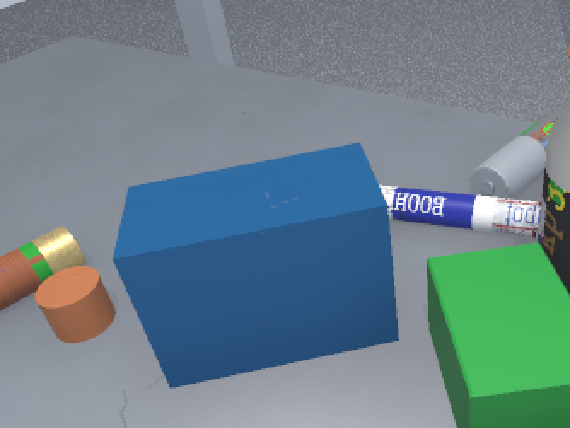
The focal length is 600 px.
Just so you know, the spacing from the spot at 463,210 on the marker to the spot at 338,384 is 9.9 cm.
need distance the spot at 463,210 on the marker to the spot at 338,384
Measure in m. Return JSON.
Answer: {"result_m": 0.099}
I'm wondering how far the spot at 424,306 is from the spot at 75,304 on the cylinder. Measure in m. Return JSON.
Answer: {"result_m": 0.136}
